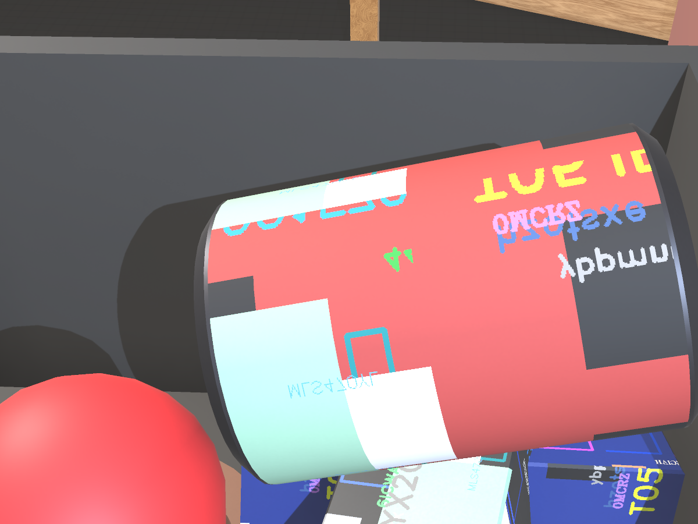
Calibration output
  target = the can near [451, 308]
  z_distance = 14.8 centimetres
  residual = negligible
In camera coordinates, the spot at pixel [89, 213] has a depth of 26.2 centimetres.
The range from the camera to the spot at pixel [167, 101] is 23.7 centimetres.
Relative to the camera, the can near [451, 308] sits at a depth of 14.8 centimetres.
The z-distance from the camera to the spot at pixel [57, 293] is 28.2 centimetres.
